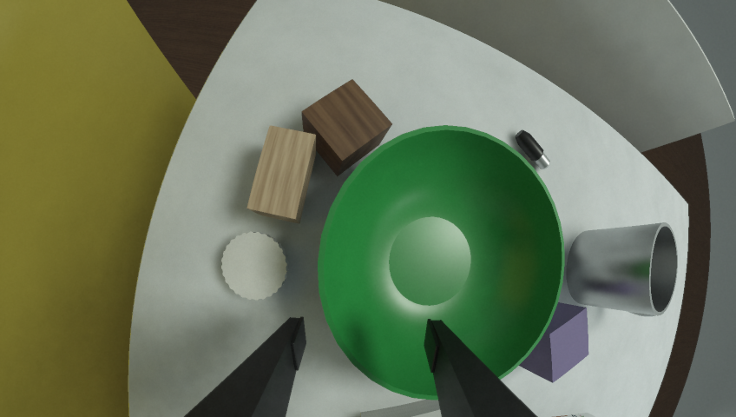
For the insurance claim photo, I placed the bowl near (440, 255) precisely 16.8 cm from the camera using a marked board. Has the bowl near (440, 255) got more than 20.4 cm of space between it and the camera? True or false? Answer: false
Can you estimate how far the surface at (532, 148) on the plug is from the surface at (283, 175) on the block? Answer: approx. 17 cm
